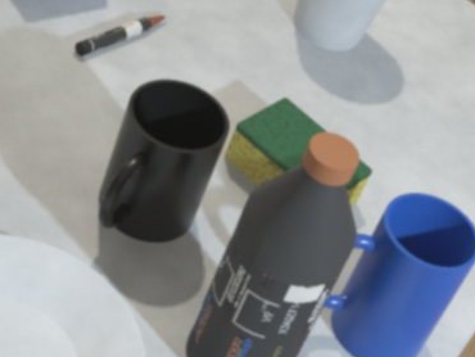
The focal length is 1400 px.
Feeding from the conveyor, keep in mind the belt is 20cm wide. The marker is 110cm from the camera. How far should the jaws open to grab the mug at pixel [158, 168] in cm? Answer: 6.8cm.
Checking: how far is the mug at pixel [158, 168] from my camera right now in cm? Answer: 91.6cm.
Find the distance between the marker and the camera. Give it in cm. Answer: 110cm.
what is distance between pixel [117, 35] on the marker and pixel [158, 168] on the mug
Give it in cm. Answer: 21cm.
